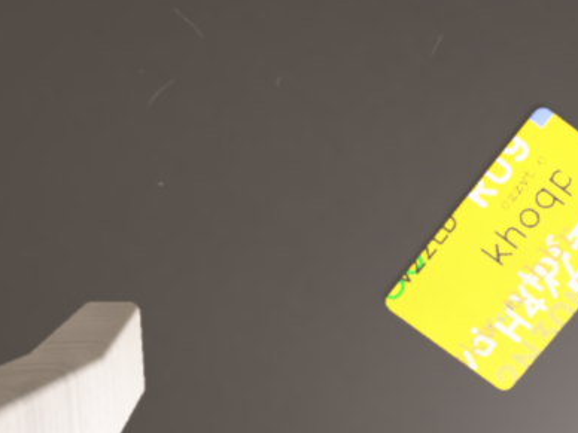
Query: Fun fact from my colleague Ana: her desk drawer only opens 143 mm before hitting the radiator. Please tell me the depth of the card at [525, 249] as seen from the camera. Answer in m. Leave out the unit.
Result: 0.308
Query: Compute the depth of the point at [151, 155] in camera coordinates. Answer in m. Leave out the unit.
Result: 0.311
